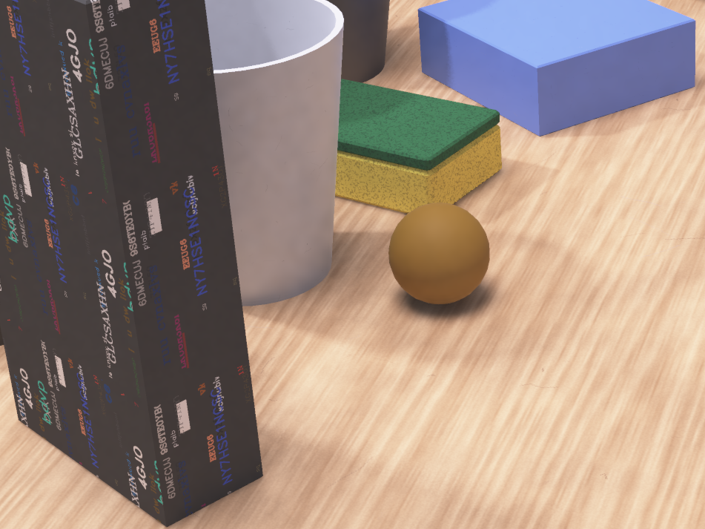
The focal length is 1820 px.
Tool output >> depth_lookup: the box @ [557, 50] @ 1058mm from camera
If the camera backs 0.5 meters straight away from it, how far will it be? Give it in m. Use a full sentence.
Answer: Going by the figure you gave, it's 1.558 meters.
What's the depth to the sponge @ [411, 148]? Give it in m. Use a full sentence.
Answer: The sponge @ [411, 148] has a depth from the camera of 0.97 meters.
